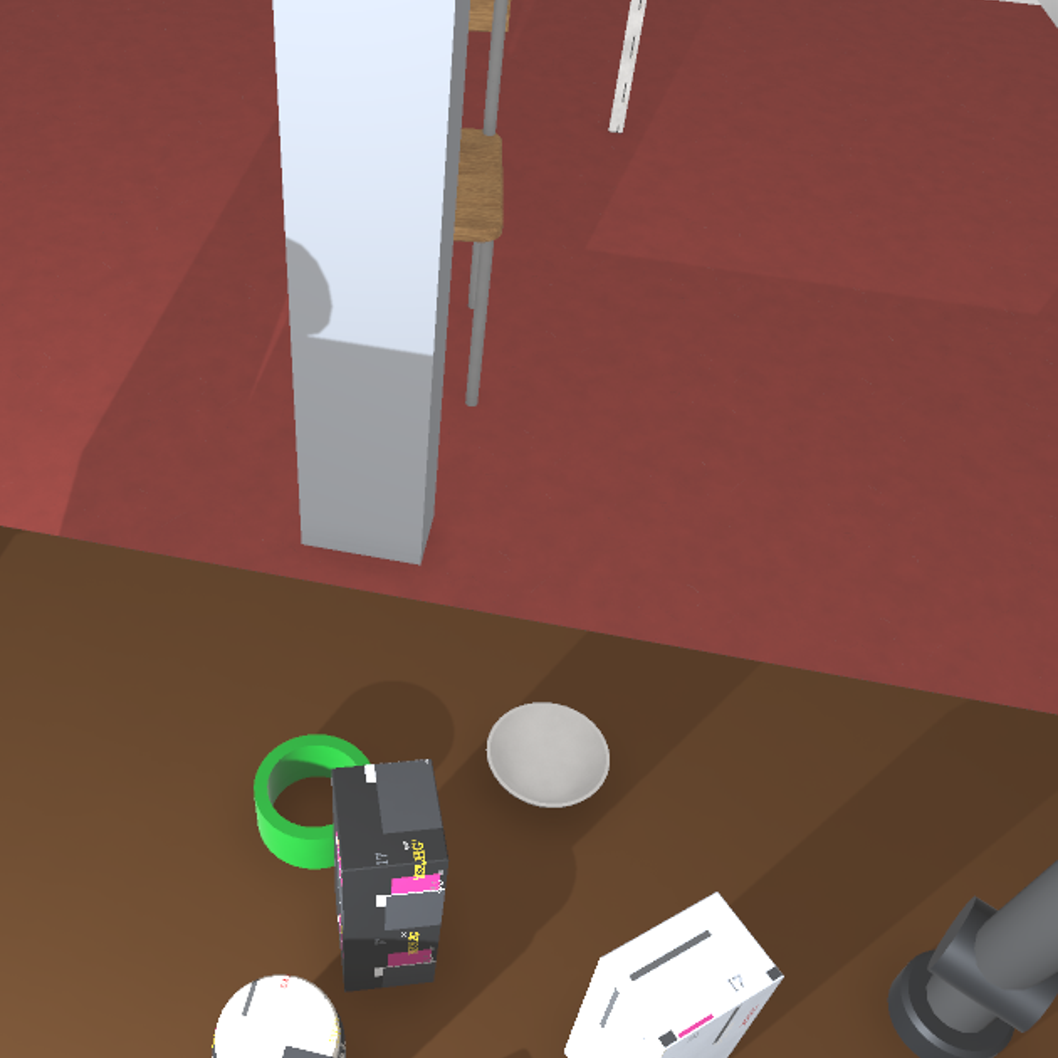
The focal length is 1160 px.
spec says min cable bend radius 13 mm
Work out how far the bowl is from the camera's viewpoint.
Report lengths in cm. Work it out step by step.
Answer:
Physical size ≈ 10.3 cm
Opposite edges: (487, 754), (608, 754)
Size in the image = 608 - 487 = 121 px
Distance from the camera = focal length · physical size / size in the image = 1160 · 10.3 / 121 = 98.7 cm
